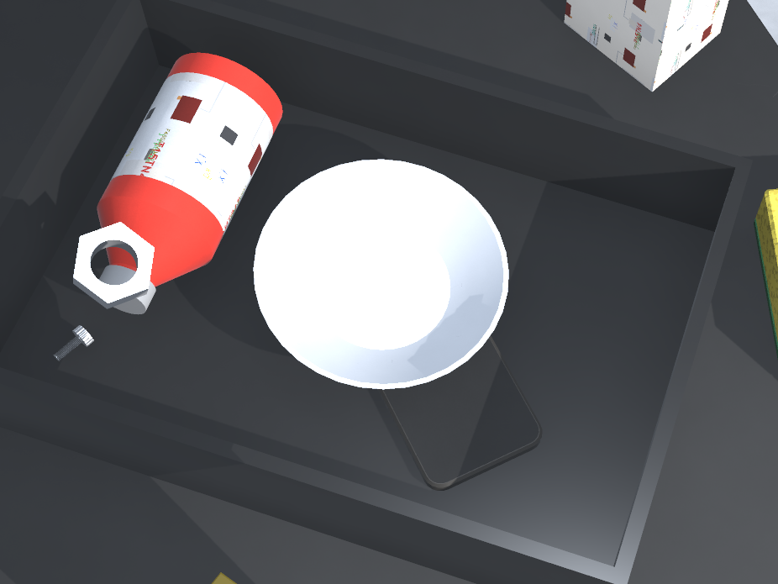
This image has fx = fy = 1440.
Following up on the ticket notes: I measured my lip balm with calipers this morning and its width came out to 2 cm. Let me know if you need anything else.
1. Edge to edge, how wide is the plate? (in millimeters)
~142 millimetres
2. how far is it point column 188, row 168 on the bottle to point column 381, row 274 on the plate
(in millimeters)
~122 millimetres
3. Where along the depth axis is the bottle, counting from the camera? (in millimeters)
~797 millimetres
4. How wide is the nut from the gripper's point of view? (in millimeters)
~38 millimetres
